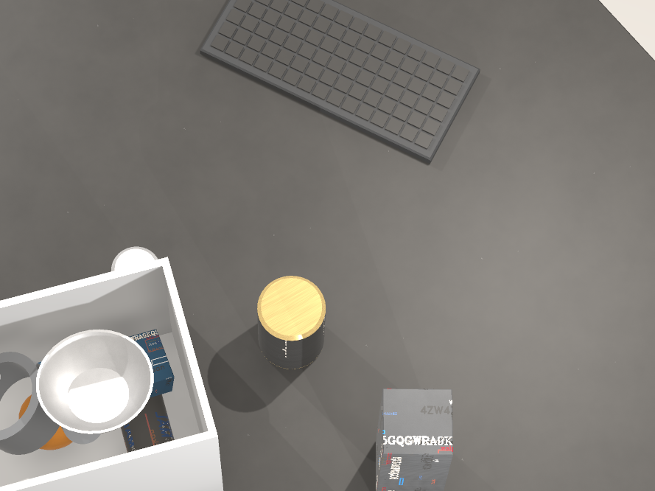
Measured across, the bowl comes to 12 centimeters.
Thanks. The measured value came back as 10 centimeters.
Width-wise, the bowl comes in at 10 centimeters.
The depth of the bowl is 200 centimeters.
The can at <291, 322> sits 205 centimeters from the camera.
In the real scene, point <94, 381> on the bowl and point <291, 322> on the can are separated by 19 centimeters, point to point.
